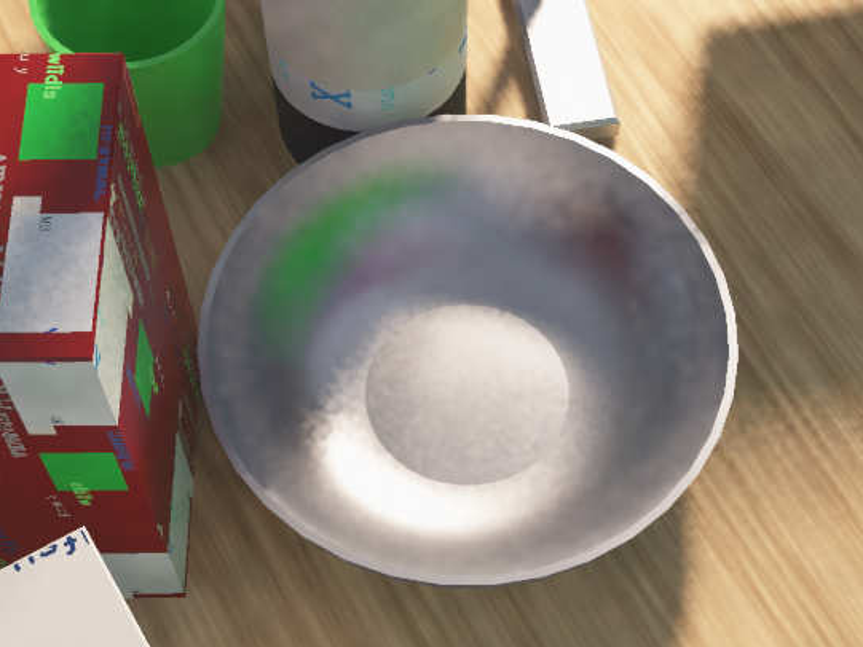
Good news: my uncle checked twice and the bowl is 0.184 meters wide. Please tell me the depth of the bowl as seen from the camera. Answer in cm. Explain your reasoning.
Real size = 18.4 cm (as stated)
Endpoints: (198, 351), (737, 351)
Apparent size = 737 - 198 = 539 px
Focal length ≈ 1690 px
Depth = focal length · real size / apparent size = 1690 · 18.4 / 539 = 57.7 cm
